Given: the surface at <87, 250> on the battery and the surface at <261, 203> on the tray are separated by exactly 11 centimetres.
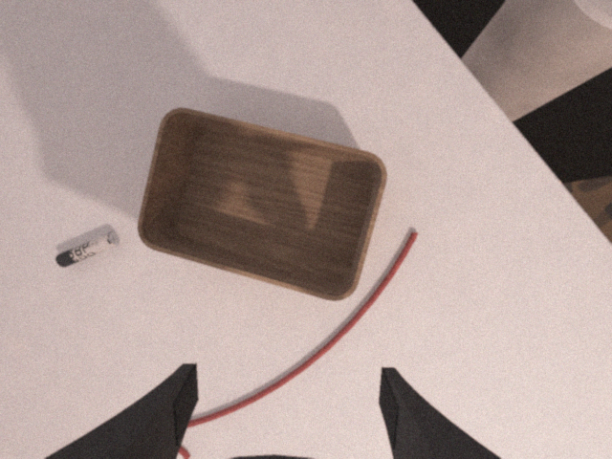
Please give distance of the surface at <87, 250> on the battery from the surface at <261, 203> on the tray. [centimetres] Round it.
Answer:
11 centimetres
